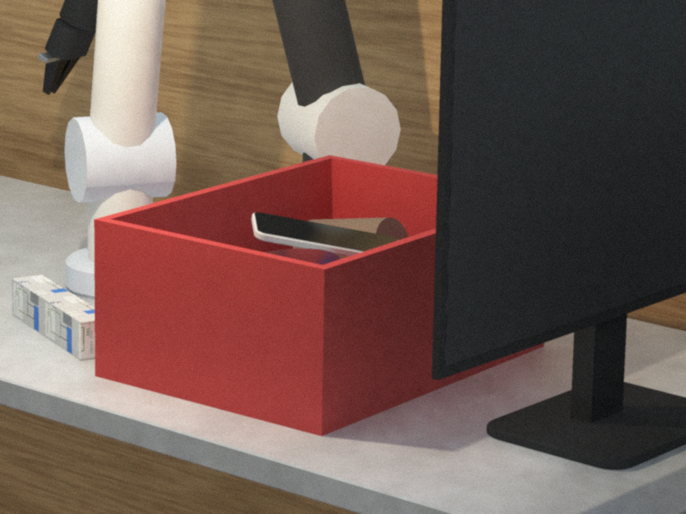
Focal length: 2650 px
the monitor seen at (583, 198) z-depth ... 2.52m.
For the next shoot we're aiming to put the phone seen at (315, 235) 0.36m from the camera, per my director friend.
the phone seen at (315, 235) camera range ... 2.78m.
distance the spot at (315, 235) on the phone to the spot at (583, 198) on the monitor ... 0.36m.
